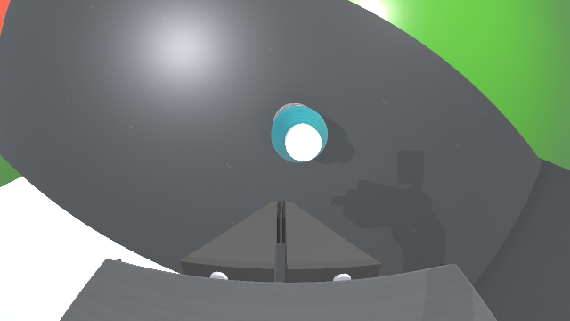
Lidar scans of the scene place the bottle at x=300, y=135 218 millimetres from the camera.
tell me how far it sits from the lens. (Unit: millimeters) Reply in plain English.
The scene depth at the bottle at x=300, y=135 is 218 millimetres.
